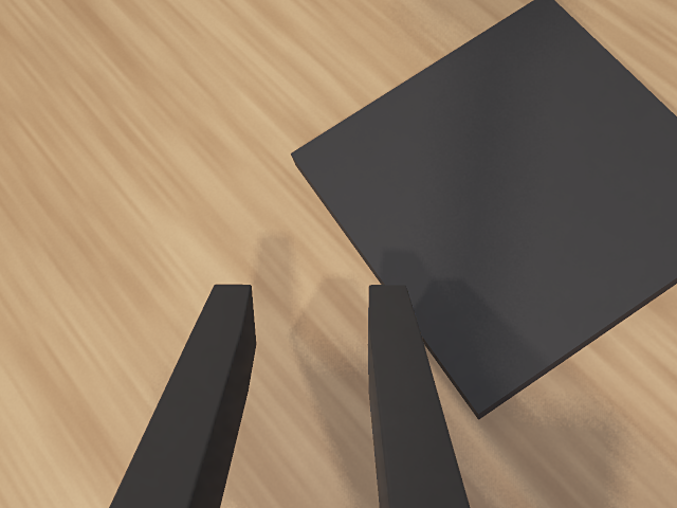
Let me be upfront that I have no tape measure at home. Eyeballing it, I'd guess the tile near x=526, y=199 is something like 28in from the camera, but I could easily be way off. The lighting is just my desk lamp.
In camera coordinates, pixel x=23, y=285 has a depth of 9in.
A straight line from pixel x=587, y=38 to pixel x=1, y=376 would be 7in long.
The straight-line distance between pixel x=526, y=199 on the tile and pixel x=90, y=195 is 5in.
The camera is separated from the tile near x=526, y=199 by 8in.
